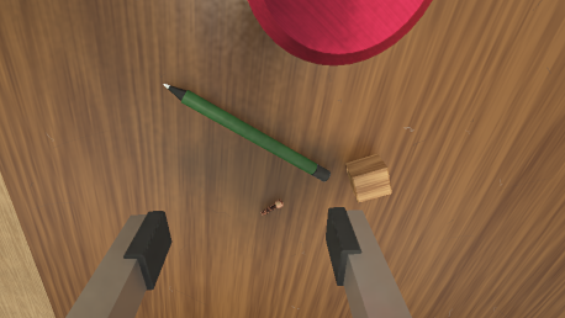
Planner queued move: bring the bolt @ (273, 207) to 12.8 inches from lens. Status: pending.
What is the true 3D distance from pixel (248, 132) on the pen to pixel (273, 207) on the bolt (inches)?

3.1 inches.

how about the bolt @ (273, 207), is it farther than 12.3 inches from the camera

No.

